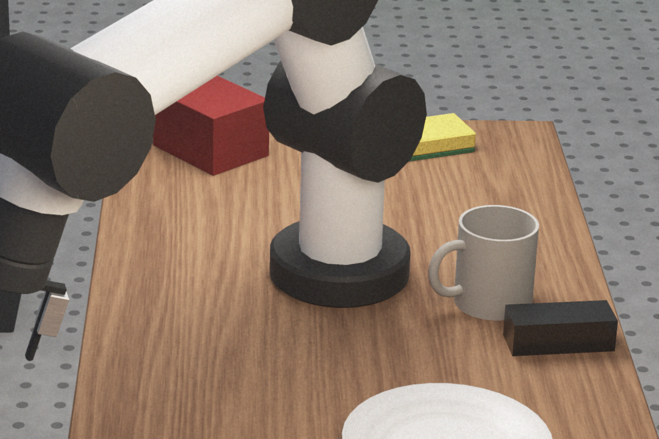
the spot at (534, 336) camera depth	1.92 m
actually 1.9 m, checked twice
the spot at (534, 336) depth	1.9 m
